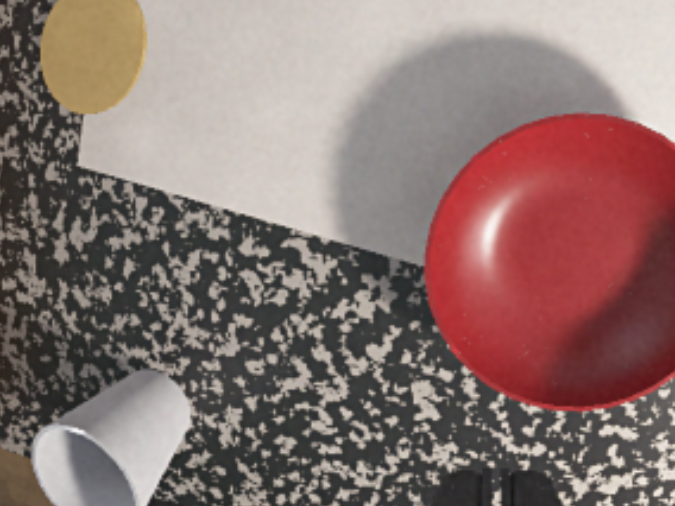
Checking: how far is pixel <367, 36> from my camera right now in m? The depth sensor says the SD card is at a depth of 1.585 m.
0.346
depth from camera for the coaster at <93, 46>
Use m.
0.387
